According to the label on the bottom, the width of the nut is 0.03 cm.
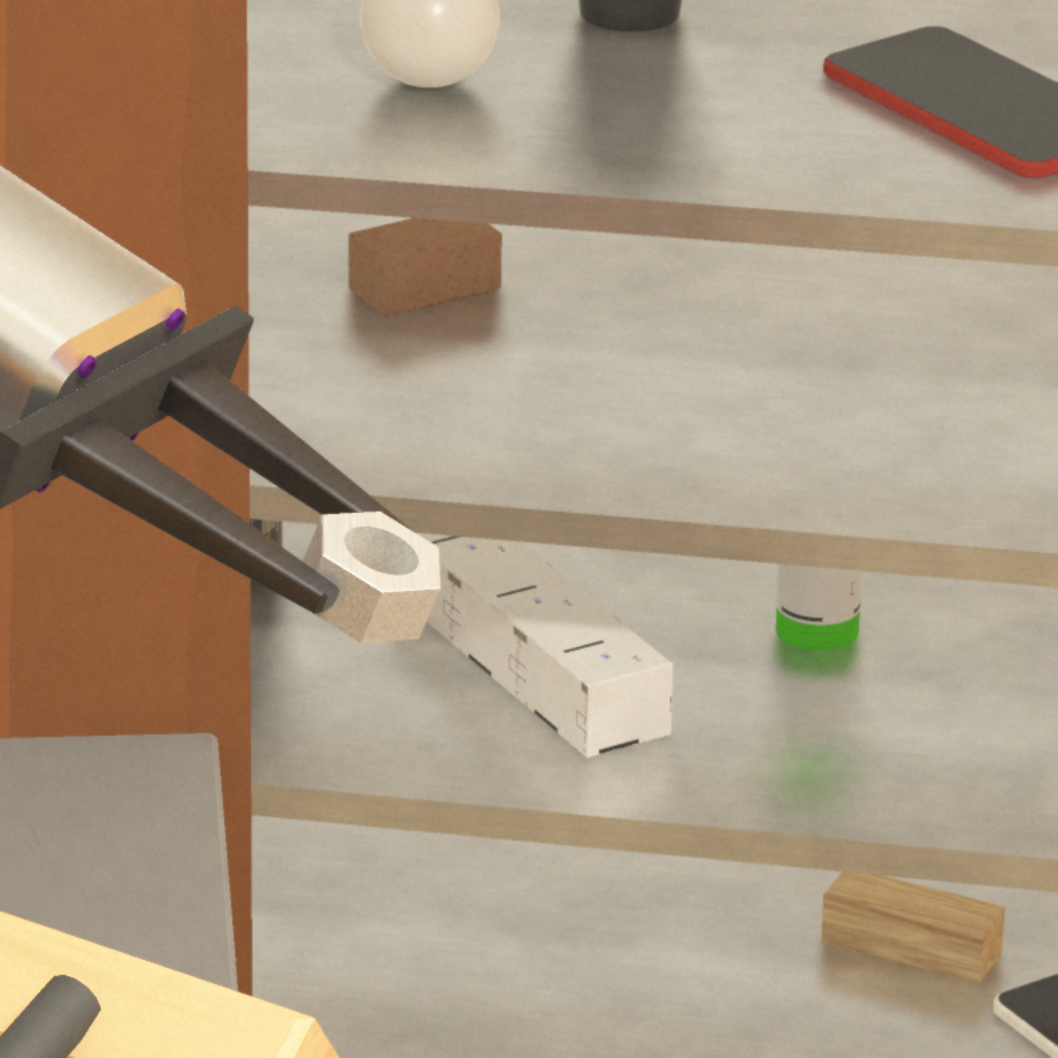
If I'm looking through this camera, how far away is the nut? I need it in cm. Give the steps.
0.03 cm can't be right, so I'll go by the picture.
Real size ≈ 2.8 cm
Opposite edges: (308, 550), (432, 604)
Size in pixels = √((432 − 308)² + (604 − 550)²) = 135 px
Focal length ≈ 5990 px
Distance from the camera = focal length × real size ÷ size in pixels = 5990 × 2.8 ÷ 135 = 124.2 cm
